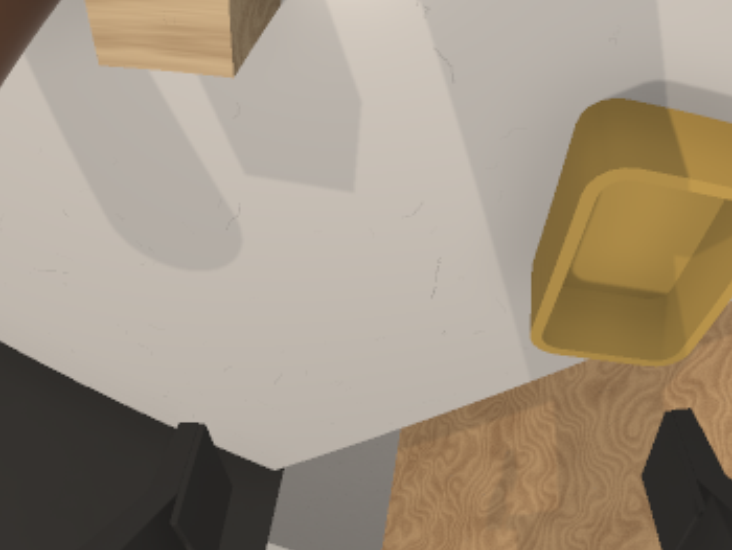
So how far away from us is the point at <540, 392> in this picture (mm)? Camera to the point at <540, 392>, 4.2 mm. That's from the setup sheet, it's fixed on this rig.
About 668 mm, going by the photo. Is 4.2 mm a typo?
